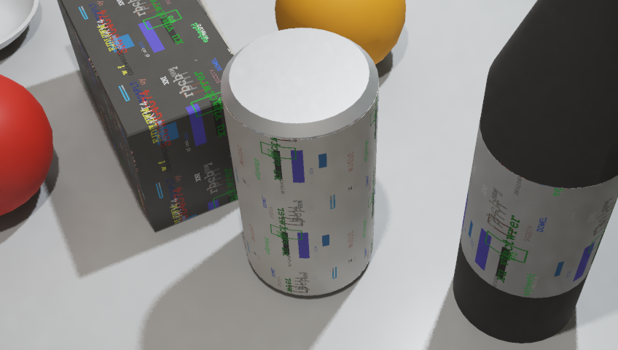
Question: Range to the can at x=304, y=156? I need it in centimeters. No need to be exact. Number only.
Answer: 33

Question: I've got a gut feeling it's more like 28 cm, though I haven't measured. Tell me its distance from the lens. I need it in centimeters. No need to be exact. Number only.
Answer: 33

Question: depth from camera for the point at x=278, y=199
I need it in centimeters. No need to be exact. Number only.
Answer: 36

